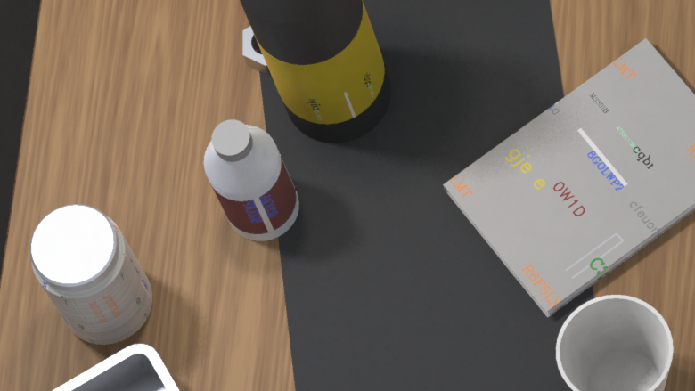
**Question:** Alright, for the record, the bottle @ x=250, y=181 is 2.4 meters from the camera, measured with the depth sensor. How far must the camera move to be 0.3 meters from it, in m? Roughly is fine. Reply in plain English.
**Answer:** That comes to 2.1 meters.

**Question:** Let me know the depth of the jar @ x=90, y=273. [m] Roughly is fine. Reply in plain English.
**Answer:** The distance from the camera to the jar @ x=90, y=273 is 2.4 meters.

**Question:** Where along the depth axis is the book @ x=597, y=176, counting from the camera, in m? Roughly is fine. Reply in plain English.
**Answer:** The scene depth at the book @ x=597, y=176 is 2.5 meters.

